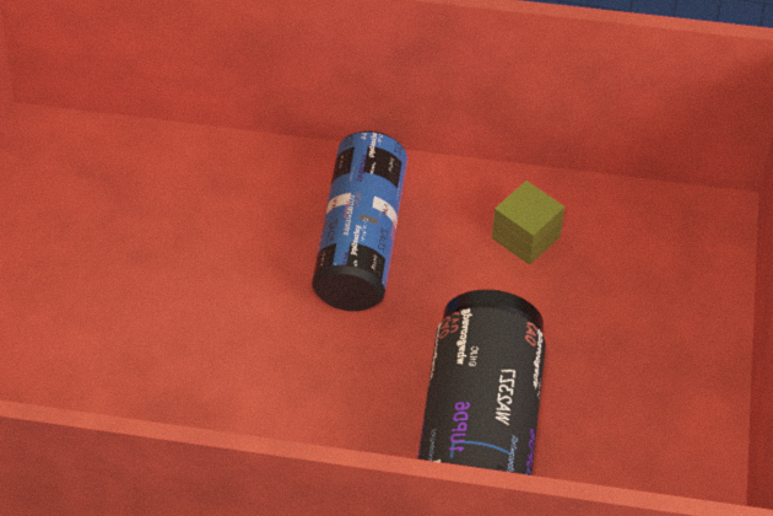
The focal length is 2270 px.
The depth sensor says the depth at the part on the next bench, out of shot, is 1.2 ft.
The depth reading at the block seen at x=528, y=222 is 5 ft.
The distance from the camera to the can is 5 ft.
